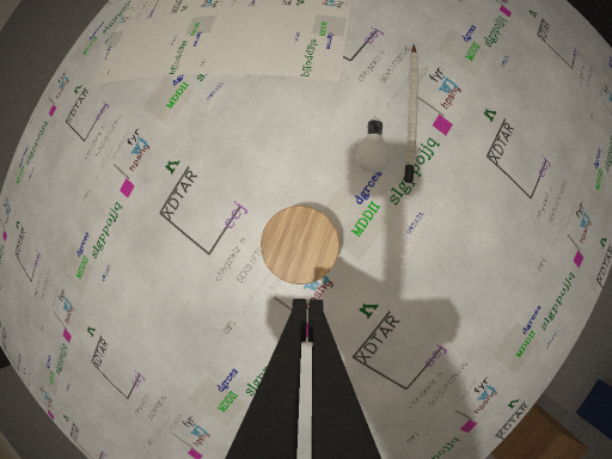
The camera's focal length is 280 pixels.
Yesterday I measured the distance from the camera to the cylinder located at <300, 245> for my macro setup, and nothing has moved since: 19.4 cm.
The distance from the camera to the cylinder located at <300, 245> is 19.4 cm.
